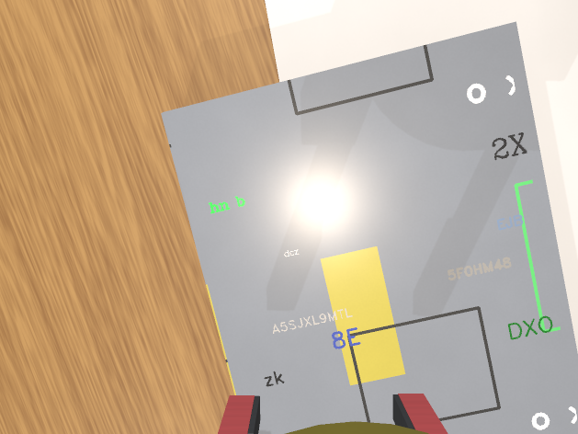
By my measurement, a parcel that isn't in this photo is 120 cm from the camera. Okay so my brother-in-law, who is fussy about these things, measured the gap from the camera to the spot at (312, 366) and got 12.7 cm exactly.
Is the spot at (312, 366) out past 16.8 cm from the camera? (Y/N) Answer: N
